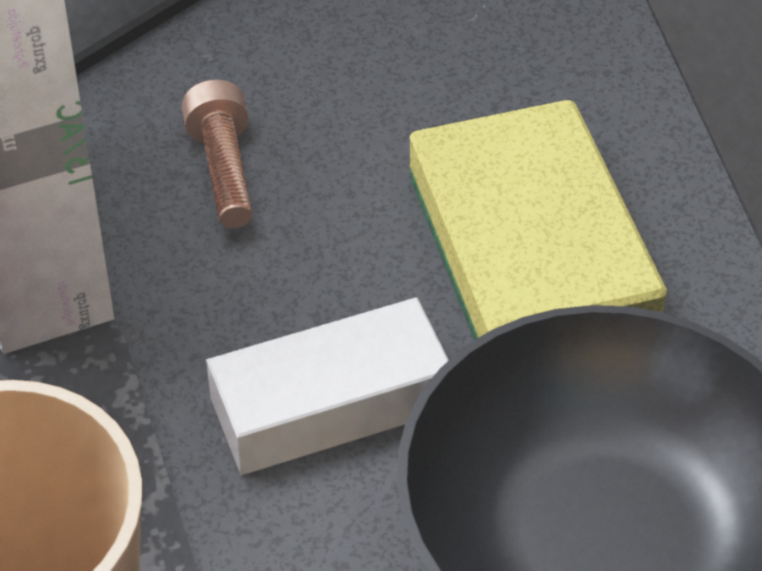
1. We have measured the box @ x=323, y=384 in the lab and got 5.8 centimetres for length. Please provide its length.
5.8 centimetres.
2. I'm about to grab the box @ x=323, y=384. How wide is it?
~2.9 centimetres.
